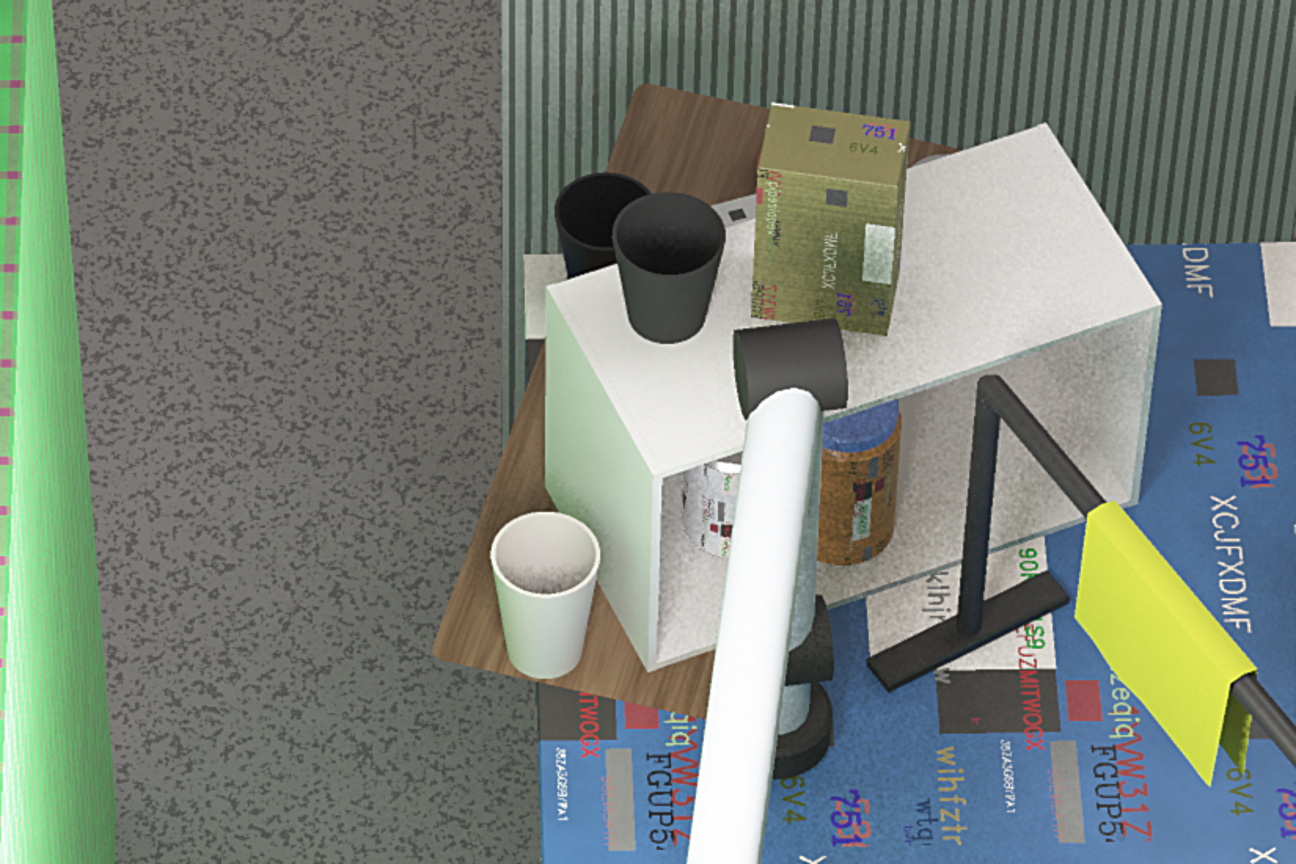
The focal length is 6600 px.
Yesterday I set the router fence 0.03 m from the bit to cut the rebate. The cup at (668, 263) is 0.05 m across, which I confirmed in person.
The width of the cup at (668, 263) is 0.05 m.
